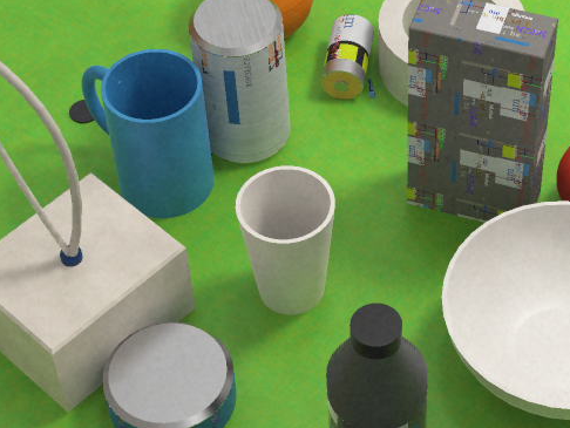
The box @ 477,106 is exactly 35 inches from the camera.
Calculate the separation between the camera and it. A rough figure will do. 35 inches
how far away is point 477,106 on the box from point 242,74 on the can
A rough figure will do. 5 inches
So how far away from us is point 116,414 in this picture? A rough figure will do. 34 inches
